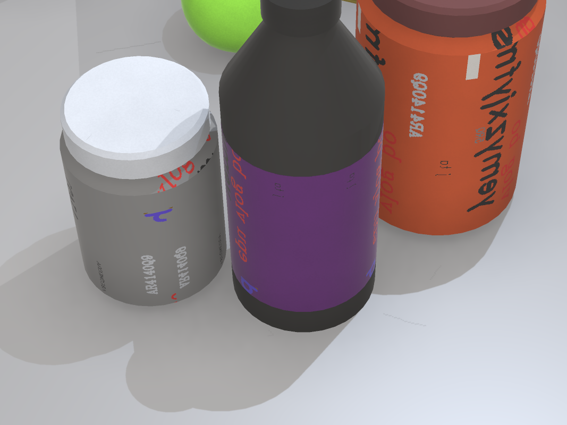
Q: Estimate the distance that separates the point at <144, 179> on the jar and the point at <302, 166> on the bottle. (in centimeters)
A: 7 centimeters
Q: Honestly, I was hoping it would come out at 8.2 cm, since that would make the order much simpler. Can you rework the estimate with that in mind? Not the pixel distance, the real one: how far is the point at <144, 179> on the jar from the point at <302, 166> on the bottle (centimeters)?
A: 7 centimeters
